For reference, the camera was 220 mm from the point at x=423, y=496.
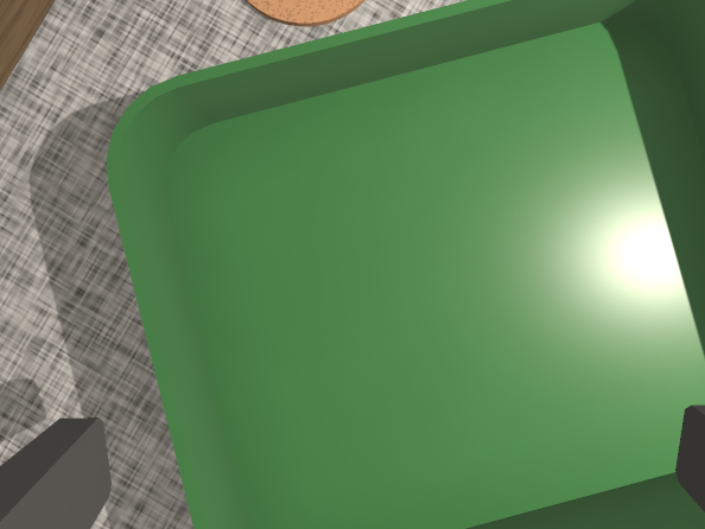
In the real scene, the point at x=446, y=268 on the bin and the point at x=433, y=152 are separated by 49 mm, point to point.
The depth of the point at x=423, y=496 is 220 mm.
